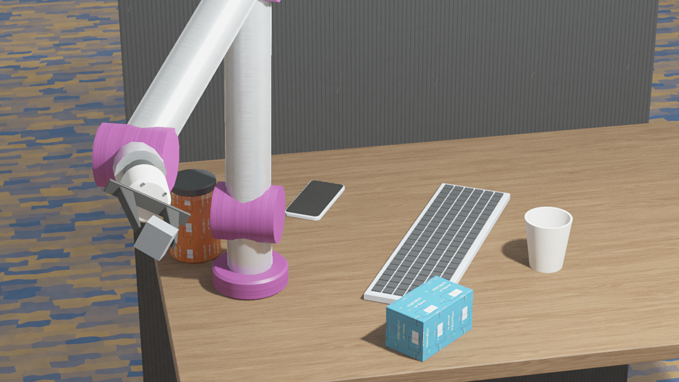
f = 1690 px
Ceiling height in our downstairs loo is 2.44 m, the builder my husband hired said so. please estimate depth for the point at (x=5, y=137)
about 5.14 m

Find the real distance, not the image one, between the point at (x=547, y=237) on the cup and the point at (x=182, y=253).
about 0.62 m

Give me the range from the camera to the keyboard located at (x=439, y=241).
about 2.93 m

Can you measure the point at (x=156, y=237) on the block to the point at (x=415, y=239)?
about 0.82 m

